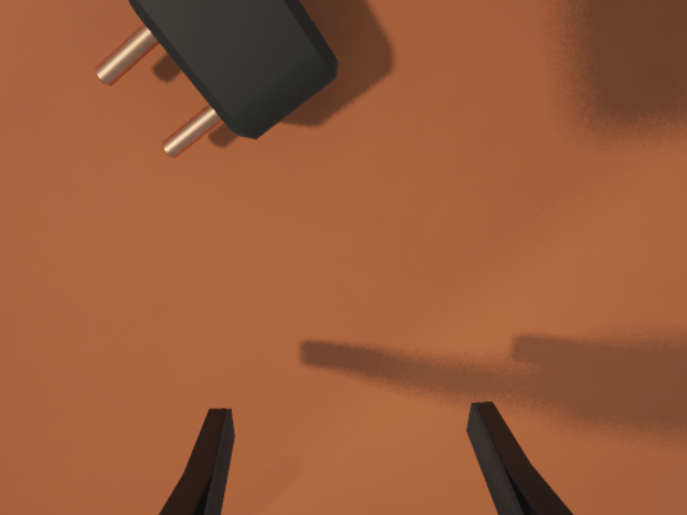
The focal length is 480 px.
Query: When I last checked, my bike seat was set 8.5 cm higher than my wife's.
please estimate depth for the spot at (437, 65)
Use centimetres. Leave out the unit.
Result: 11.5
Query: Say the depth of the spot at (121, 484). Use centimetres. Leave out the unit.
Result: 17.7
